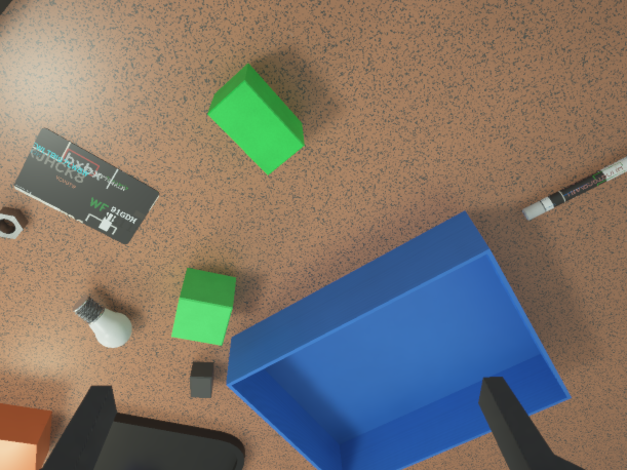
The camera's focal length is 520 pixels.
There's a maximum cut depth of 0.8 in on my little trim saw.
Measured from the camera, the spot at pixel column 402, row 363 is 18.4 in away.
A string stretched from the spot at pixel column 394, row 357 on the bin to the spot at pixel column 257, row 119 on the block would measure 10.3 in.
